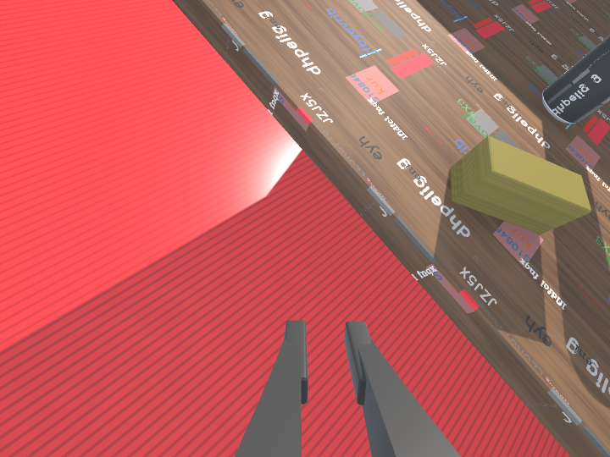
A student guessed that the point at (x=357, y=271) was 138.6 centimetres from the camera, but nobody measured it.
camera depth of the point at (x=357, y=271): 106.3 centimetres.
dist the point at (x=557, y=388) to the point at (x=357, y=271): 83.9 centimetres.
